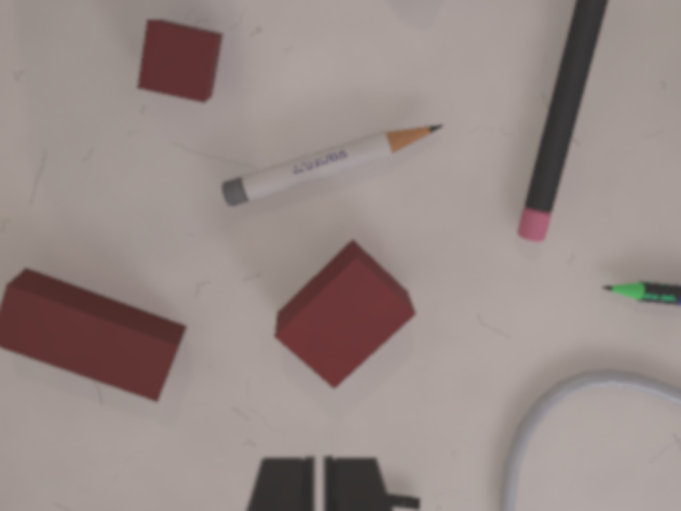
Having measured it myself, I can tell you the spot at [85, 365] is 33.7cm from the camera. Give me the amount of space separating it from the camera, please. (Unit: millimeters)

Using the given value, 337 millimetres.

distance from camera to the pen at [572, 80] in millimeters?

The camera is 318 millimetres from the pen at [572, 80].

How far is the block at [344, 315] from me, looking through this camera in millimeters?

329 millimetres from the camera.

